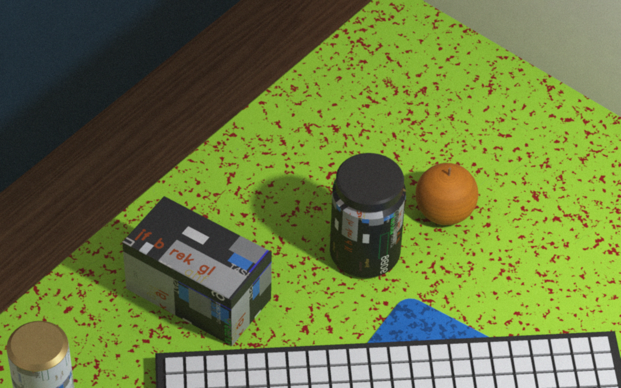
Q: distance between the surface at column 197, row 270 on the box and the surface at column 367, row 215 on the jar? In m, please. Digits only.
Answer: 0.17
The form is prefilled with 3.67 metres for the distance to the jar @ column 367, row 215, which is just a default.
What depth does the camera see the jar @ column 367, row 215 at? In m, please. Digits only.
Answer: 1.83
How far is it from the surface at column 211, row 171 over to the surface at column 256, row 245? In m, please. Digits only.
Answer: 0.18
